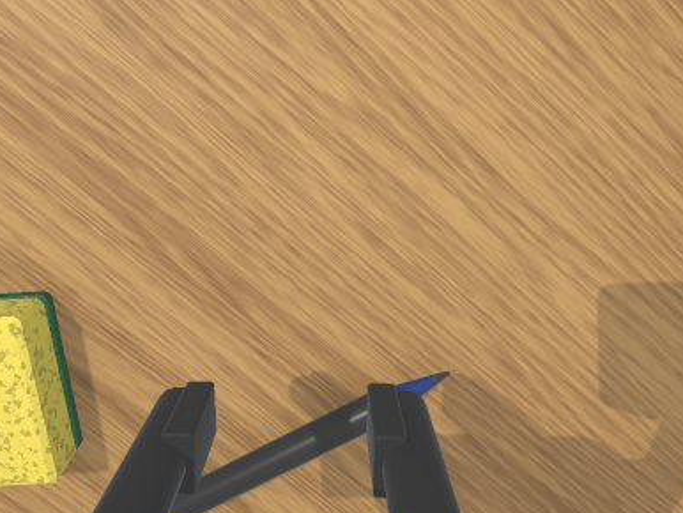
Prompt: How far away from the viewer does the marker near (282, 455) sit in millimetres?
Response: 229 millimeters

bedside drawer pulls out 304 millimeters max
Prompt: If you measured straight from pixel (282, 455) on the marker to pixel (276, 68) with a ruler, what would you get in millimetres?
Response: 139 millimeters

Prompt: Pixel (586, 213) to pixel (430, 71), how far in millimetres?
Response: 72 millimeters

